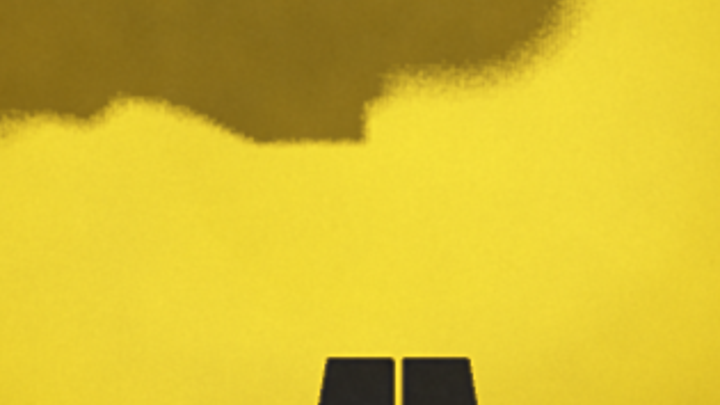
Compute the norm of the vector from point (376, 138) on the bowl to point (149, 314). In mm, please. 63 mm.
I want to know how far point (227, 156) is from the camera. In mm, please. 163 mm.
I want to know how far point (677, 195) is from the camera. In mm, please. 163 mm.
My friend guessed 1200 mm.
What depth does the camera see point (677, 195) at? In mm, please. 163 mm.
